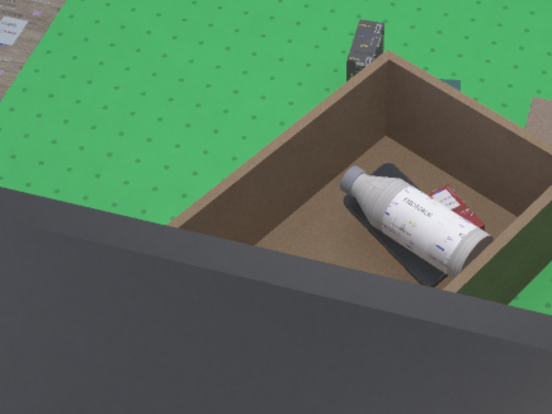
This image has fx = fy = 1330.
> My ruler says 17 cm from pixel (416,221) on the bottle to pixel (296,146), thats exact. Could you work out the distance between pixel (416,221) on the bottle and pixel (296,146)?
17 cm
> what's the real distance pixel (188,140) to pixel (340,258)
approx. 27 cm
